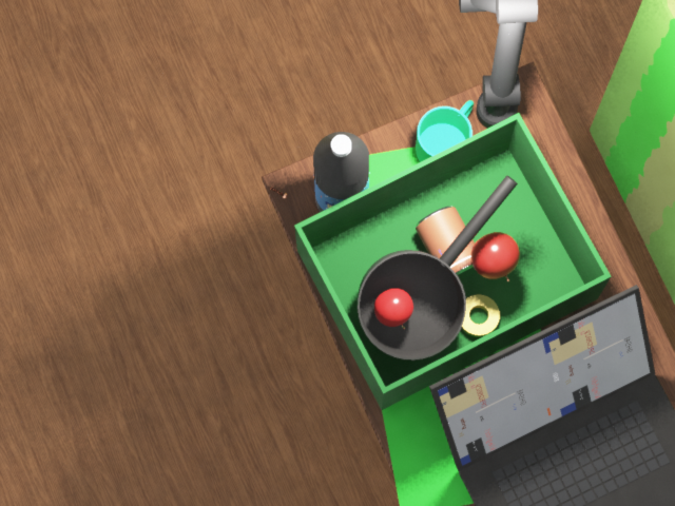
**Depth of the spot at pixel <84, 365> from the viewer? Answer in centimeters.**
387 cm from the camera.

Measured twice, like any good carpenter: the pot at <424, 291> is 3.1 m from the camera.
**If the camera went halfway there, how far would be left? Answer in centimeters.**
Going by the figure you gave, it's 155 cm.

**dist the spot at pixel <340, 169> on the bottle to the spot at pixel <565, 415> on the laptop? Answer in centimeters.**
Straight line: 55 cm.

